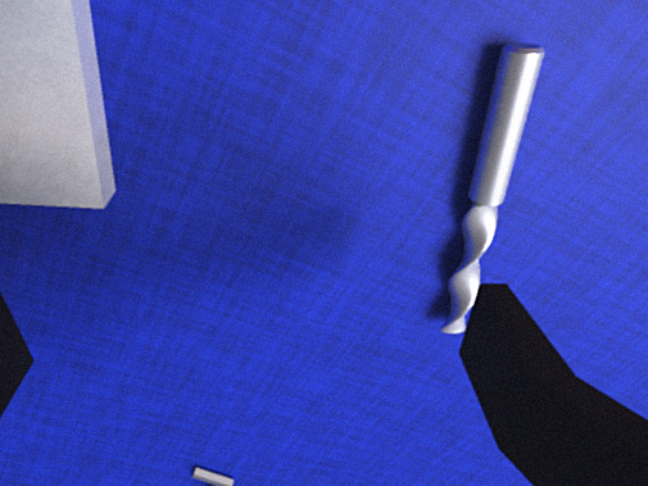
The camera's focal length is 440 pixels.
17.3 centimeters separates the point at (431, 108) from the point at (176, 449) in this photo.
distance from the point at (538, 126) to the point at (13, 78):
13 centimeters.
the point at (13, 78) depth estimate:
9.1 centimeters.
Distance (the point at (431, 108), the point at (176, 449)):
17.3 centimeters.
